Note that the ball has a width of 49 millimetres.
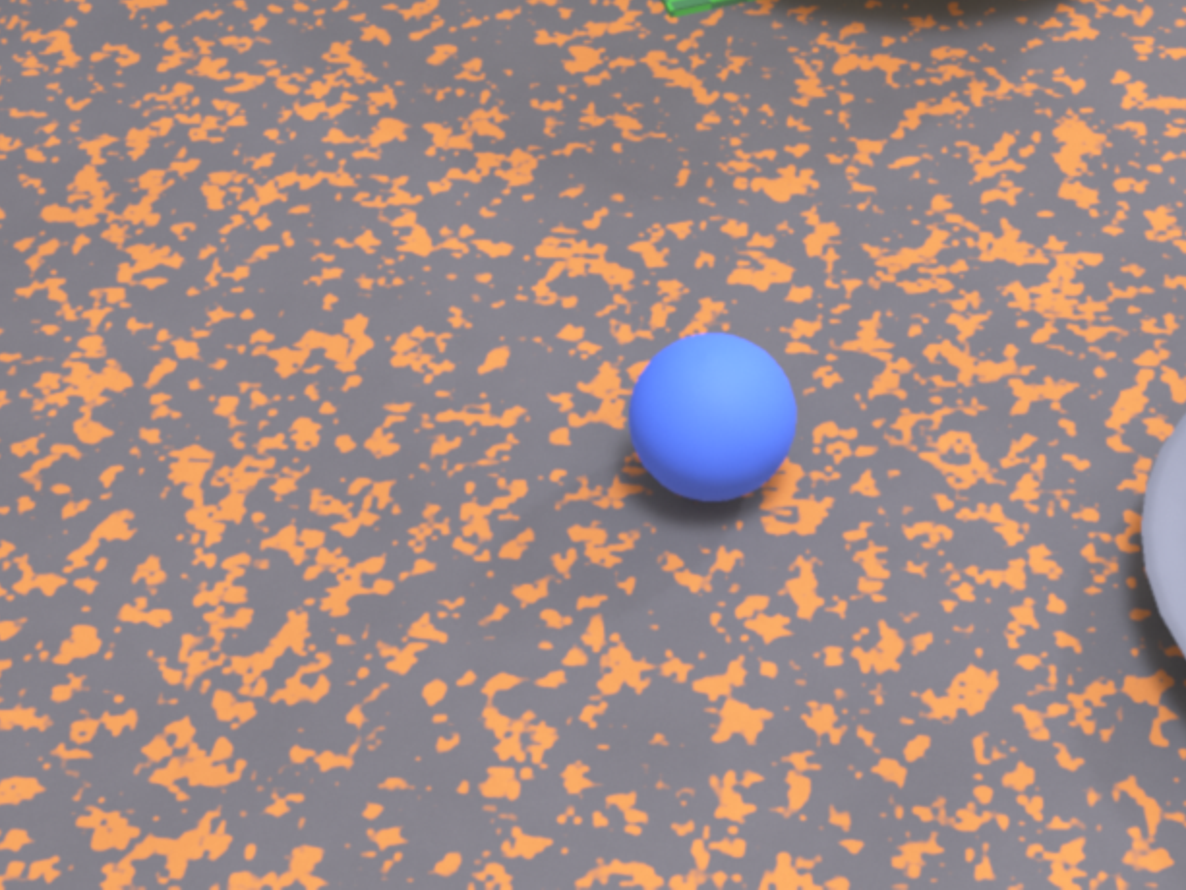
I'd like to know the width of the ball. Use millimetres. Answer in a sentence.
No need to estimate: it's 49 millimetres.
